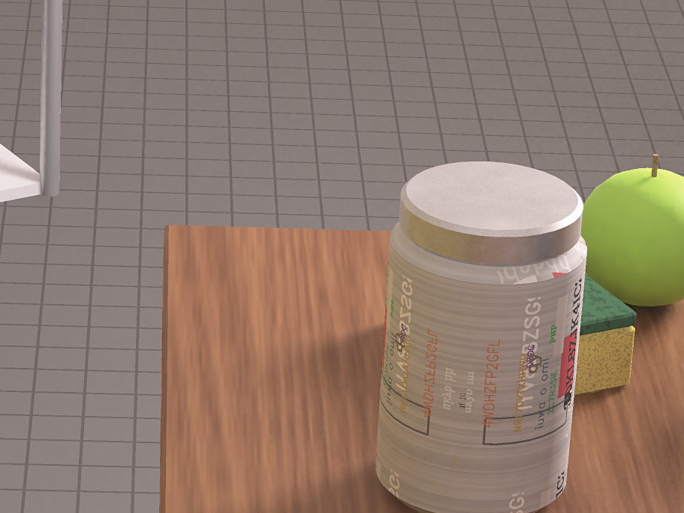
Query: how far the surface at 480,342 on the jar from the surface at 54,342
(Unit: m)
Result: 1.62m.
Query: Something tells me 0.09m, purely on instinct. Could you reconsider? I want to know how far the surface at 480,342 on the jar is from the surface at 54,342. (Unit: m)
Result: 1.62m.
